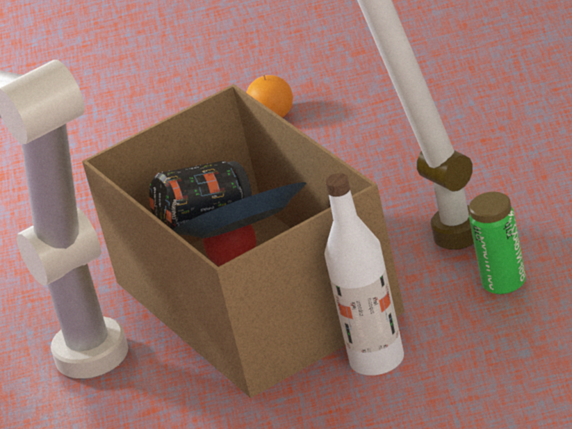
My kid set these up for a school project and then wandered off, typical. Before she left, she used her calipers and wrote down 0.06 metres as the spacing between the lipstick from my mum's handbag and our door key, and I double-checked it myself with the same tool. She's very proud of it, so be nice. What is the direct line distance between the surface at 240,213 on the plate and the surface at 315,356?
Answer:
Approximately 0.22 metres
